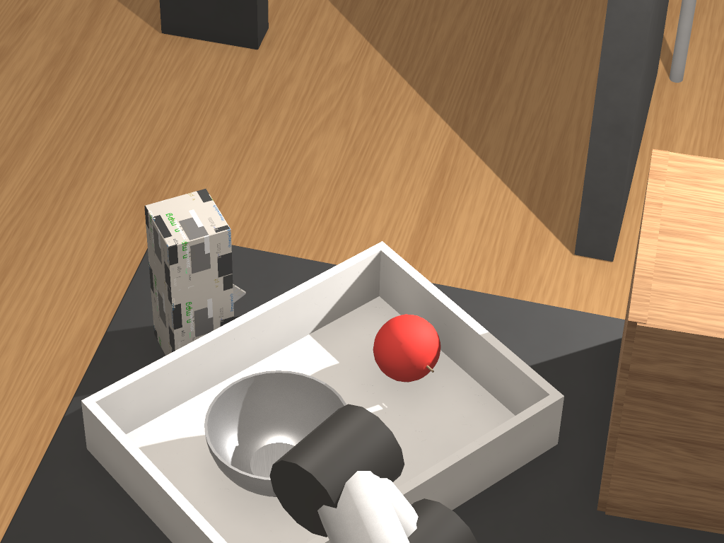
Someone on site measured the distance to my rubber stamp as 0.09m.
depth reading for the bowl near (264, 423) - 2.03m
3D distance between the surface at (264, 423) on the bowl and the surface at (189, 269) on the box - 0.18m
